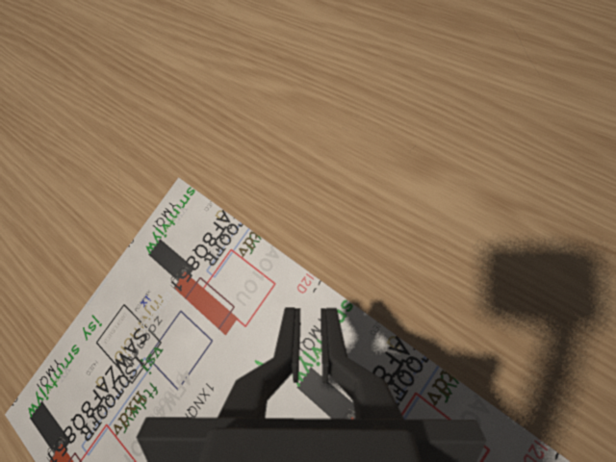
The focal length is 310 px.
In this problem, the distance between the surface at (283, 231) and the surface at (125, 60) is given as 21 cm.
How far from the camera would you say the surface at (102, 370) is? 19.6 cm
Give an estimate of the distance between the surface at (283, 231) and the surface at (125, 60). 21 cm
